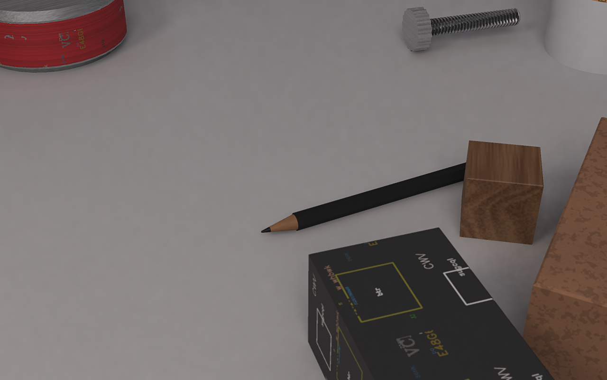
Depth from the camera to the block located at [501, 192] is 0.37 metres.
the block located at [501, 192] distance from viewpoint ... 0.37 metres
